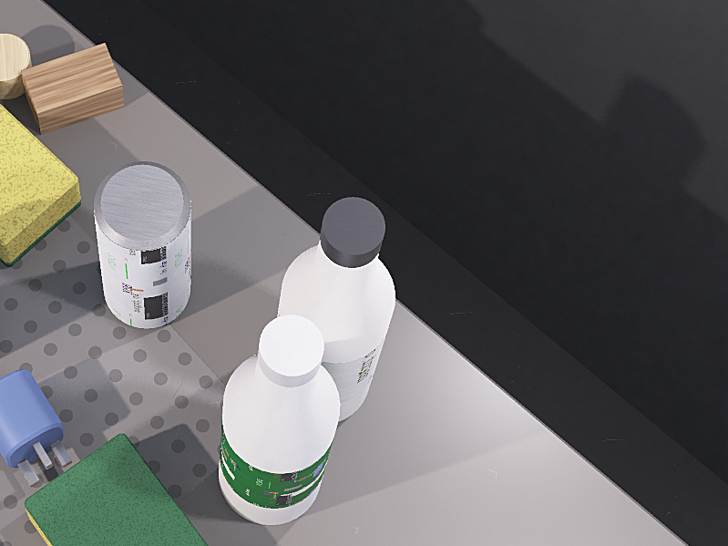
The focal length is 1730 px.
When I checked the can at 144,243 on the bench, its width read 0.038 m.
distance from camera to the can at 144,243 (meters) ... 0.69
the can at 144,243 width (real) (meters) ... 0.038
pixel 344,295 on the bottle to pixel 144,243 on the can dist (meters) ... 0.09
